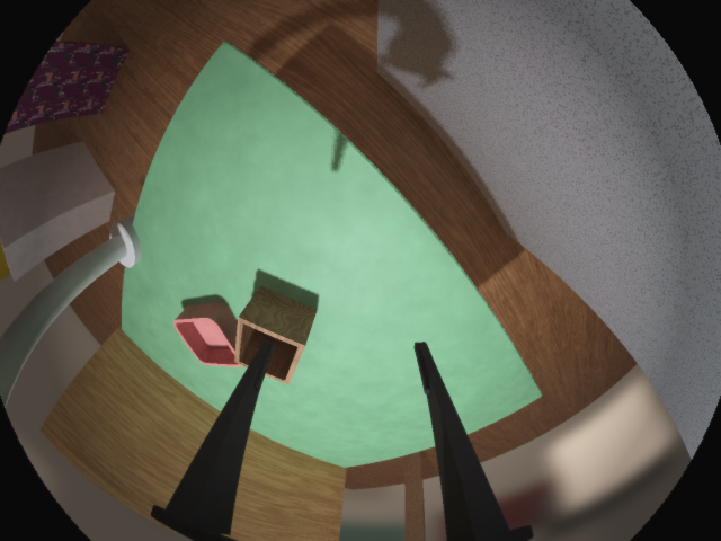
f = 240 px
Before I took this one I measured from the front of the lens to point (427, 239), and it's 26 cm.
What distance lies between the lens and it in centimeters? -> 26
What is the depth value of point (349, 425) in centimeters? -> 48.4
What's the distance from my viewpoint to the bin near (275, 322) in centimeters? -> 26.4
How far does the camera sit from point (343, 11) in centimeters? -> 56.5
